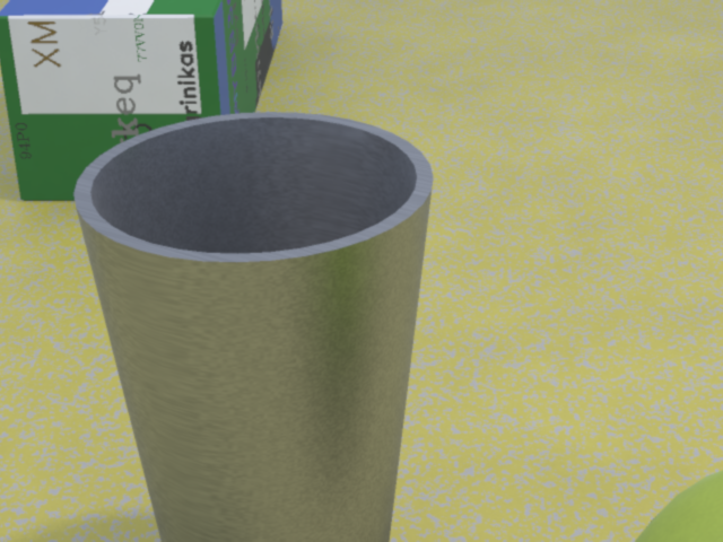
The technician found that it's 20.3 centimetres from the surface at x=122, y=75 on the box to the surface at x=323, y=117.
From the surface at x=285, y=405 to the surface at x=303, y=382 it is 0.7 centimetres.
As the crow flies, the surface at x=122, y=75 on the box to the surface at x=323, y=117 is 20.3 centimetres.
